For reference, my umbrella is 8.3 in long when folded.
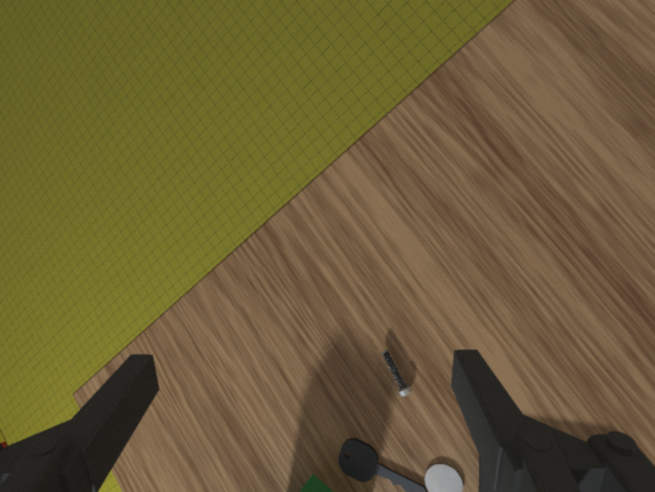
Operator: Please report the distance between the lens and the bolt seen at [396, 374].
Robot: ~10.3 in.
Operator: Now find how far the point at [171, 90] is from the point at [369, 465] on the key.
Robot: ~44.6 in.
